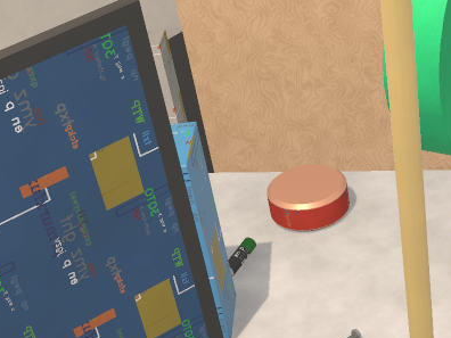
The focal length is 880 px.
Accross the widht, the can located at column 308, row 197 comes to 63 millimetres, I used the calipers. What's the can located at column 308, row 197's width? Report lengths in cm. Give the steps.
True size = 6.3 cm (as stated)
There's nothing to calculate: the width is 6.3 cm.
